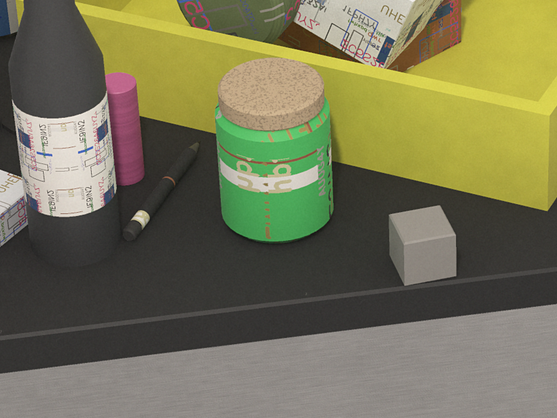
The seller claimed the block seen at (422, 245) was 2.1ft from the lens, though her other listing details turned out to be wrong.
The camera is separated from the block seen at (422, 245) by 5.2ft.
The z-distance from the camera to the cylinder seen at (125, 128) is 5.5ft.
